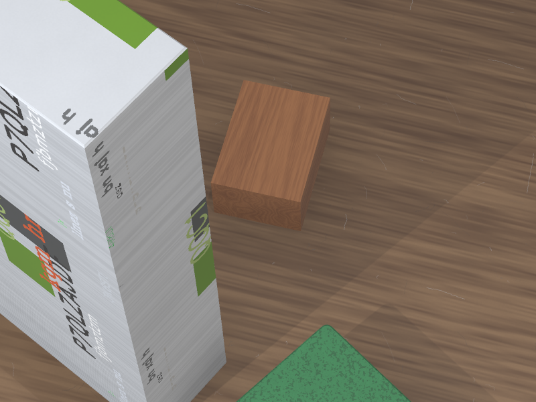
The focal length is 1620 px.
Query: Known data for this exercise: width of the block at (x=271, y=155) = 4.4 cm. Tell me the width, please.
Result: 4.4 cm
